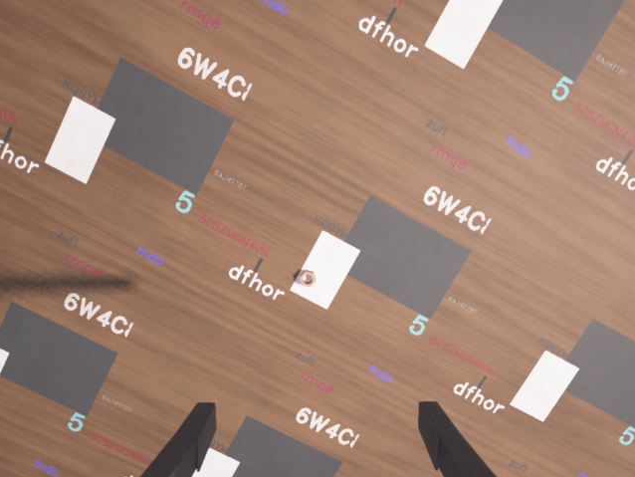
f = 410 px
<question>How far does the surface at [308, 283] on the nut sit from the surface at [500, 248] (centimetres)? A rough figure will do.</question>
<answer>Roughly 17 cm.</answer>
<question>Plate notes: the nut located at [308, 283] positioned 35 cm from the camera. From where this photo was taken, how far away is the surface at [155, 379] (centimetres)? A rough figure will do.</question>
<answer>Roughly 37 cm.</answer>
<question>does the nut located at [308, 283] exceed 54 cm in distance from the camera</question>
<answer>No.</answer>
